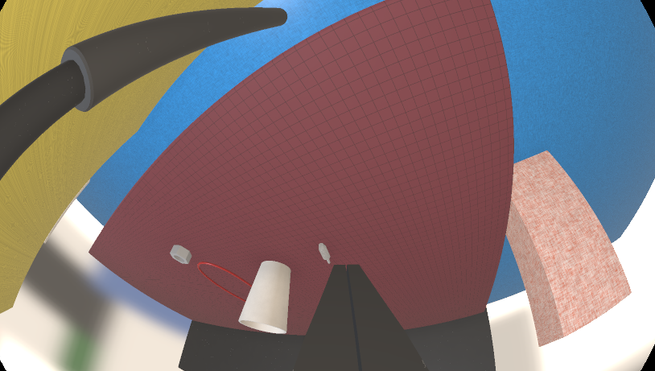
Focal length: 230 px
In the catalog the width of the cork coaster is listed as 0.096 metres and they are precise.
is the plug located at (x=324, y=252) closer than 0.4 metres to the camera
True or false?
True

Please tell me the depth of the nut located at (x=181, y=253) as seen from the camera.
0.367 metres

